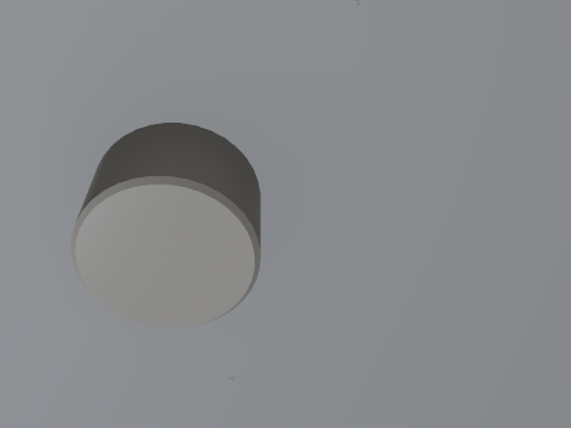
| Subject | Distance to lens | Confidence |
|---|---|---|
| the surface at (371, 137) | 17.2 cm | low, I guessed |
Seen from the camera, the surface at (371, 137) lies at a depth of 18.9 cm.
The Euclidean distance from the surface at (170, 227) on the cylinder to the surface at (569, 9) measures 10.9 cm.
